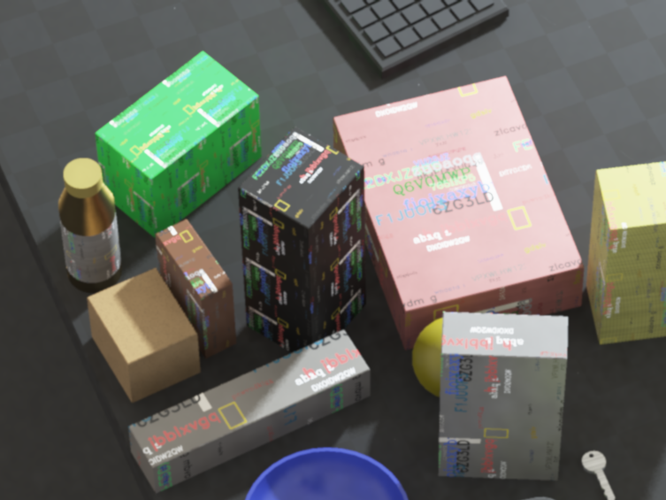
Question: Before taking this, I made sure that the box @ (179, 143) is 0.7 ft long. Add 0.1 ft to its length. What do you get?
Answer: 0.8 ft

